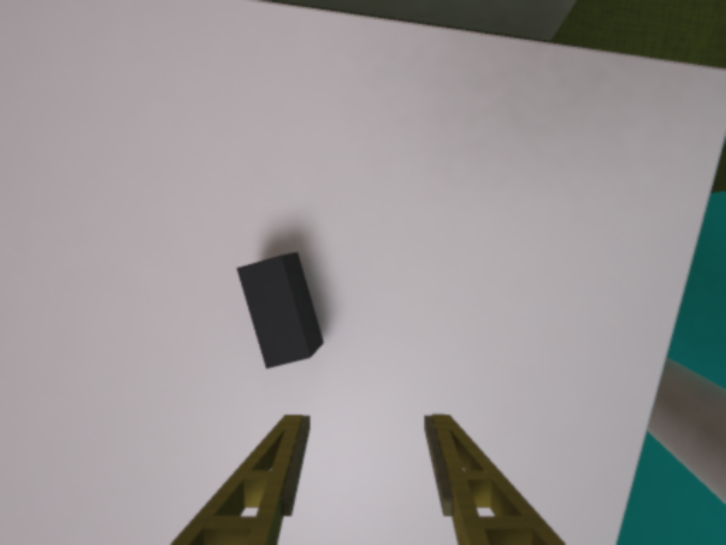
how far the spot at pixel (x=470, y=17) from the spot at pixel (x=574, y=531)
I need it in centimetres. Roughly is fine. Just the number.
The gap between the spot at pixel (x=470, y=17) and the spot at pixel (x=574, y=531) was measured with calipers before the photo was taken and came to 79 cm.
79
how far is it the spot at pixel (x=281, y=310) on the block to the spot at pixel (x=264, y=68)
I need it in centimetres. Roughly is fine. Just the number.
13
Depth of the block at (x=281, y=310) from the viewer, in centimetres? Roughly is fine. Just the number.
24
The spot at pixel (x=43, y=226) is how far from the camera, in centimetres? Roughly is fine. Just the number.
29
